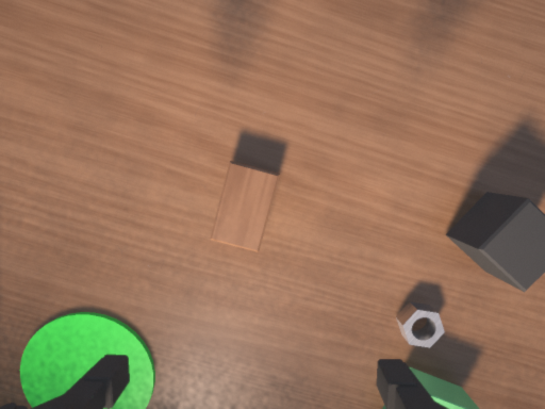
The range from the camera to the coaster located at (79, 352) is 10 inches.
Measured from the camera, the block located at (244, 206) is 9 inches away.
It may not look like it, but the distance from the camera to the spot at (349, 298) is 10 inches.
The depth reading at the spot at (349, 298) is 10 inches.
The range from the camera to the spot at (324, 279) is 10 inches.
